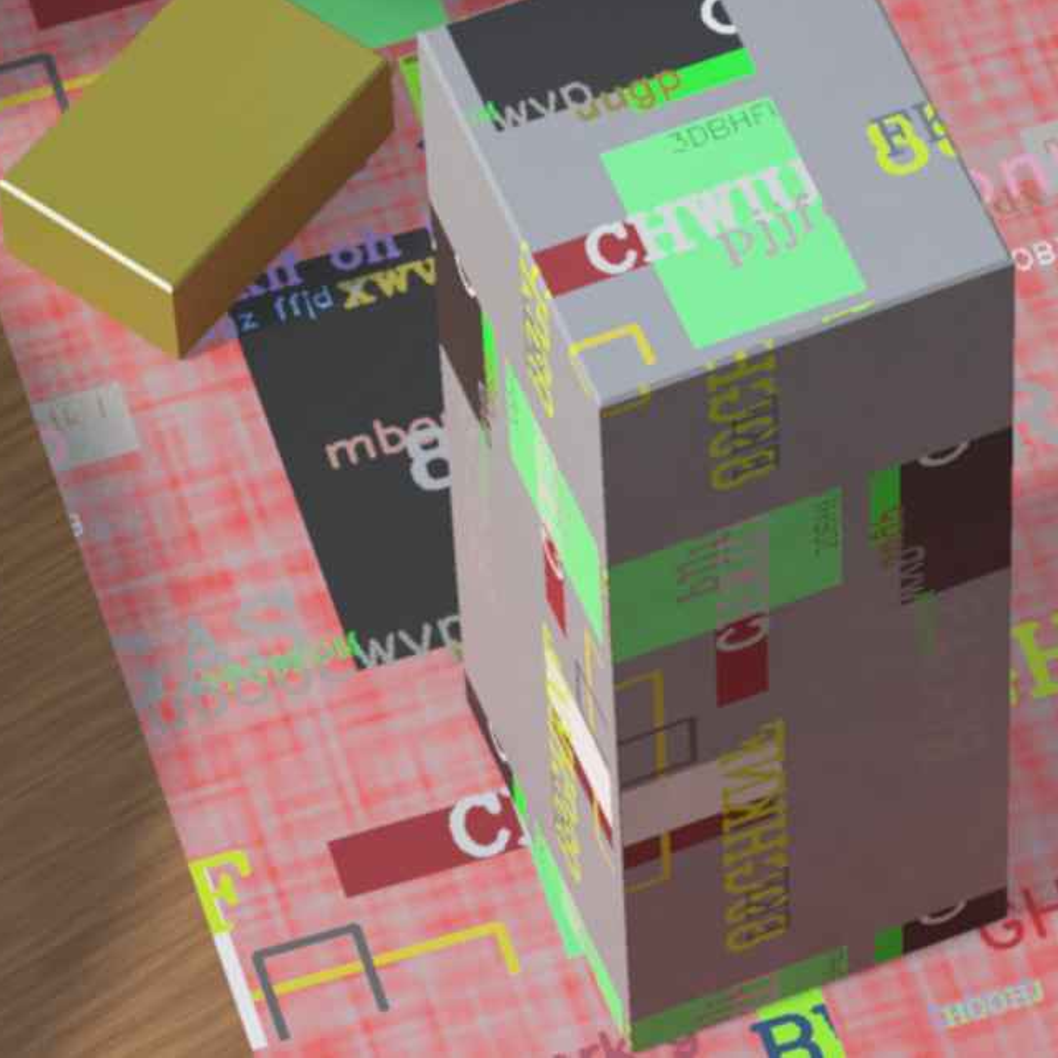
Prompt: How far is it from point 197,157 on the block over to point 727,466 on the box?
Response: ~0.23 metres

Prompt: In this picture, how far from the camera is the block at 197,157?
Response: ~1.7 metres

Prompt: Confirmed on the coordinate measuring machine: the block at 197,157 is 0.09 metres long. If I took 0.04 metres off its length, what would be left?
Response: 0.05 metres

